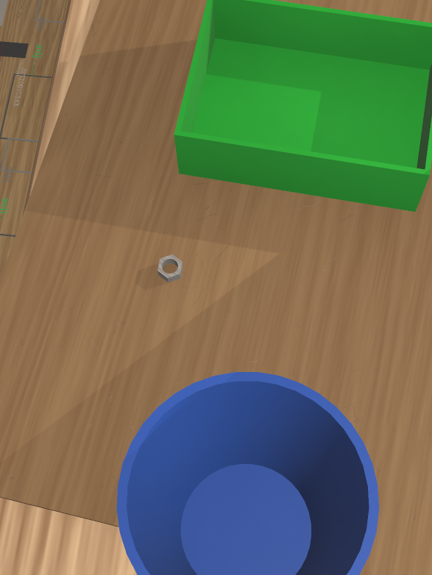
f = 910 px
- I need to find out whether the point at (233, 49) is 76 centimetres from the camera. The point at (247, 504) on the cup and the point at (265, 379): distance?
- about 7.9 centimetres
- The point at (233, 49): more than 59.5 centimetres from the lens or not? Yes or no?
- no
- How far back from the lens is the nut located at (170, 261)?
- about 38.6 centimetres
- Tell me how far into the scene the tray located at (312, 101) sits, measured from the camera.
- about 41.3 centimetres
